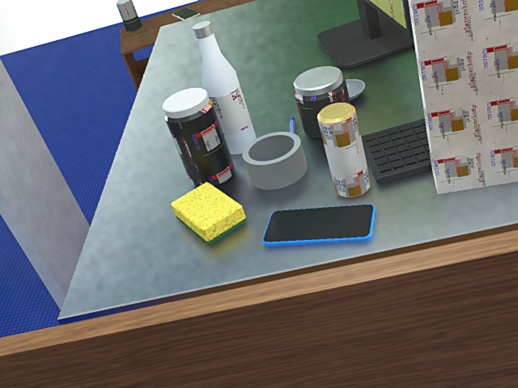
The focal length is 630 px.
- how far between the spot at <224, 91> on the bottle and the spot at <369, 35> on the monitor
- 0.444 metres
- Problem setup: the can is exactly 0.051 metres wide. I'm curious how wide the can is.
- 0.051 metres
